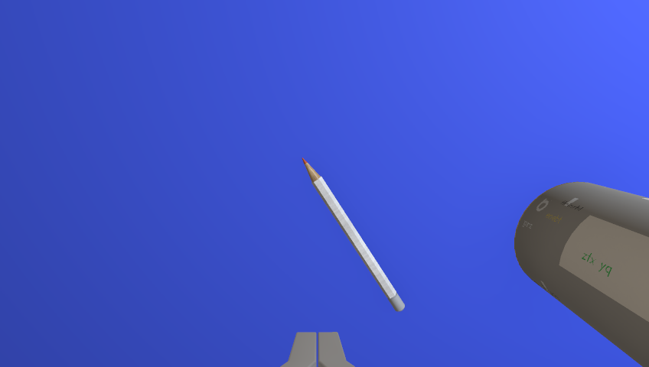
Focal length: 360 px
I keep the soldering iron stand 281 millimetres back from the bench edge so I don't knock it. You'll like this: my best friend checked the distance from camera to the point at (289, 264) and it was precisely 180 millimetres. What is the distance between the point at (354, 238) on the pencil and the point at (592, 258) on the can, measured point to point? Straight line: 92 millimetres.
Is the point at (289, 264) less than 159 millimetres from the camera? no
